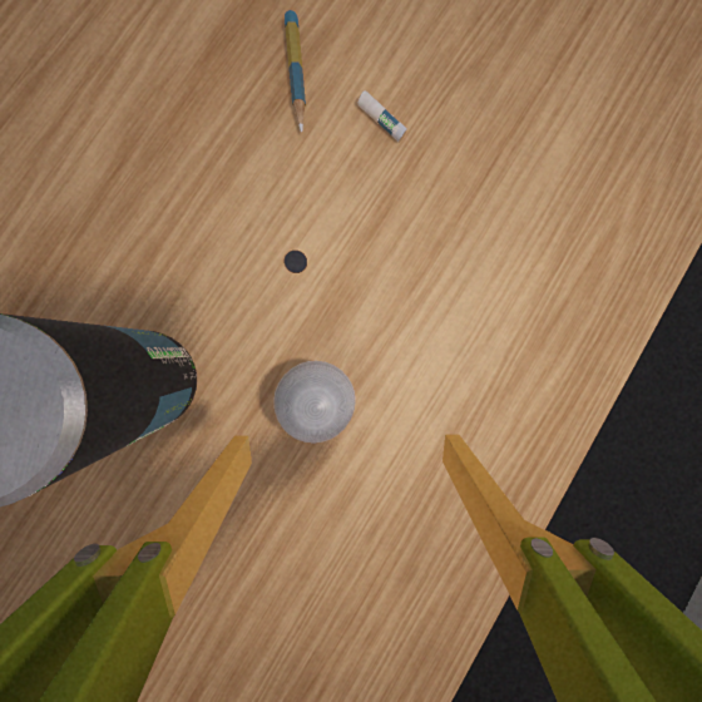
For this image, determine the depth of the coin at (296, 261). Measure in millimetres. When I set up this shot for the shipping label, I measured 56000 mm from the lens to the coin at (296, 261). Roughly 218 mm. The 56000 mm figure must have the wrong number or unit.
